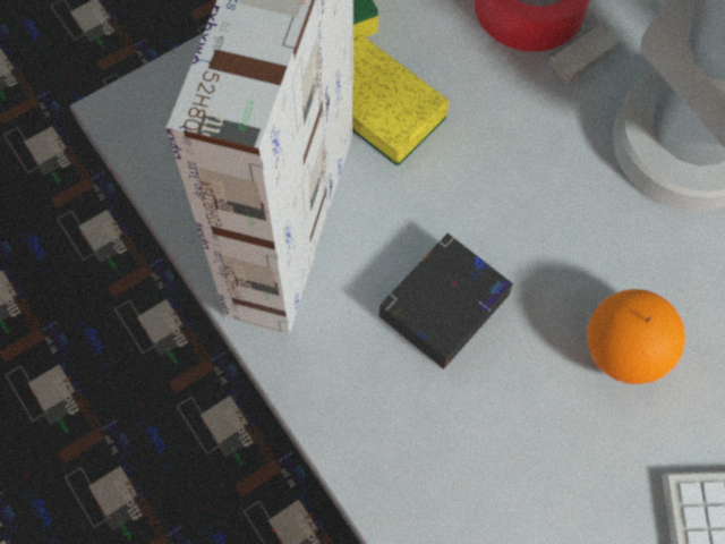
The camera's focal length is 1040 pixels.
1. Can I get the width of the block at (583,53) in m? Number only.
0.031
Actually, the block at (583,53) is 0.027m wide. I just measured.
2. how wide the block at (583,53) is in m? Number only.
0.027
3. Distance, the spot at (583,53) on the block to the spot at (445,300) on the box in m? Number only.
0.256
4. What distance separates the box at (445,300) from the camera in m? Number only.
0.763
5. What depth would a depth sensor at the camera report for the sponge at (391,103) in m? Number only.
0.826
